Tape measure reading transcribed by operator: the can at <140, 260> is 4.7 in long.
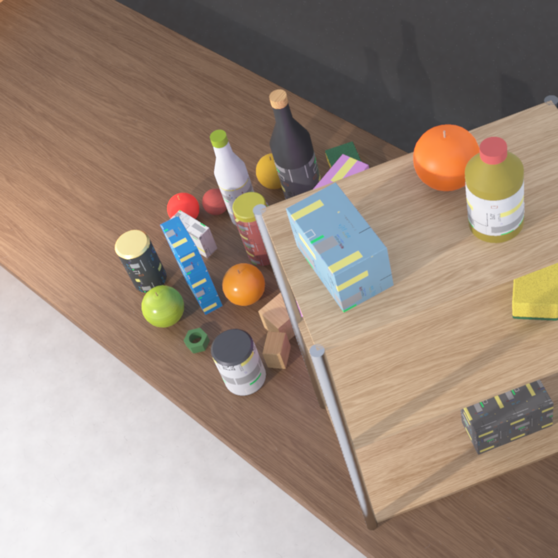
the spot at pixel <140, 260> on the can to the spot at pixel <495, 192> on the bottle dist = 34.7 in
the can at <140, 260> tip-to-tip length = 4.7 in
